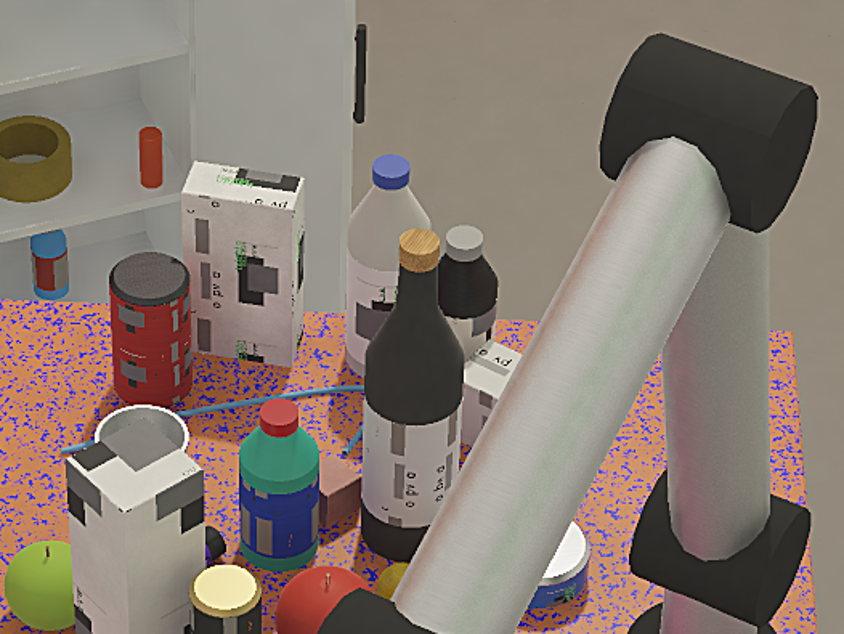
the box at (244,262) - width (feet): 0.3
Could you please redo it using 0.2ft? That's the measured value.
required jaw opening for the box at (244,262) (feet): 0.2
